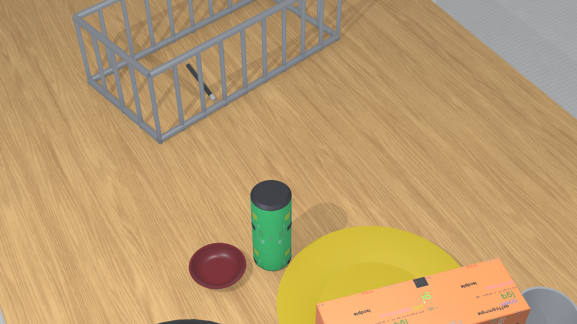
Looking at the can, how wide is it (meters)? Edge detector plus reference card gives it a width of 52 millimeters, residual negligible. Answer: 0.052 m
